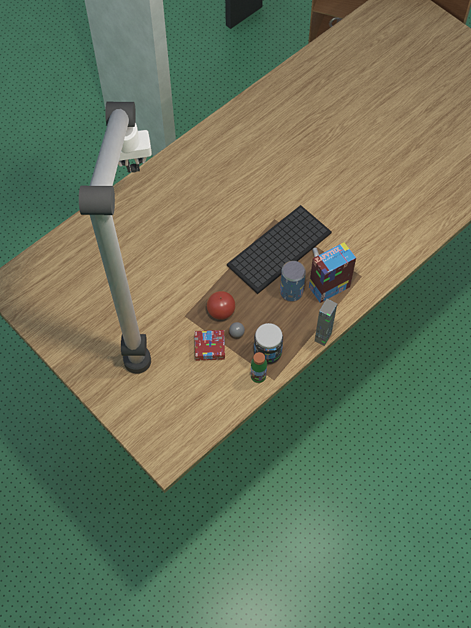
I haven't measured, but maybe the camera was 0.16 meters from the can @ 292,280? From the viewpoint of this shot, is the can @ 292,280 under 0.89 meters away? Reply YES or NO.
NO
